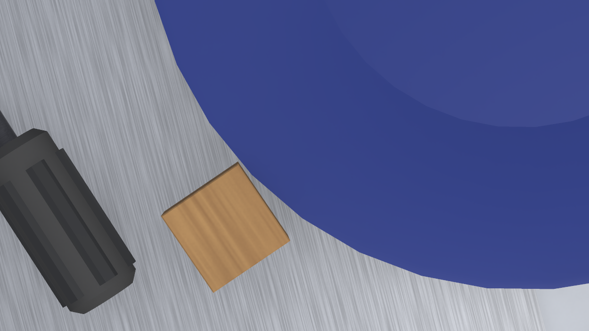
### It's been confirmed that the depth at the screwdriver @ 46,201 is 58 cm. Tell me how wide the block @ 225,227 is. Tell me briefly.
3 cm

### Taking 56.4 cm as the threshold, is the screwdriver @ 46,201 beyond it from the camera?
yes

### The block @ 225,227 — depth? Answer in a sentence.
That's 57.8 cm.

